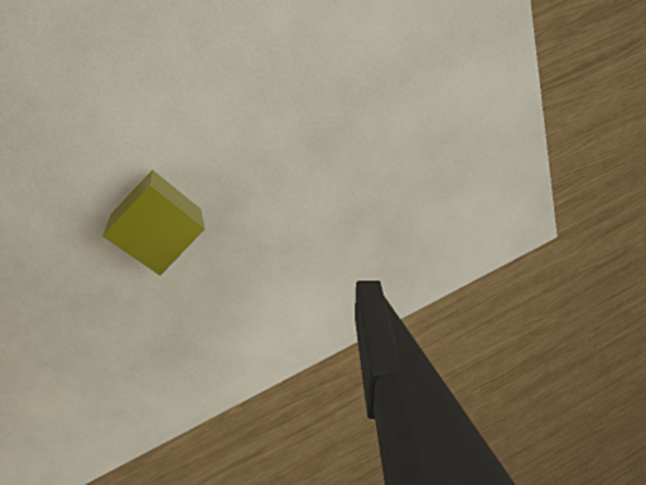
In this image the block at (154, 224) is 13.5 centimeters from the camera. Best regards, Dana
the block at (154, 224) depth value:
13.5 centimeters
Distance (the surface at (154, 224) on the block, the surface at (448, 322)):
125.1 centimeters
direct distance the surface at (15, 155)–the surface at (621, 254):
164.2 centimeters
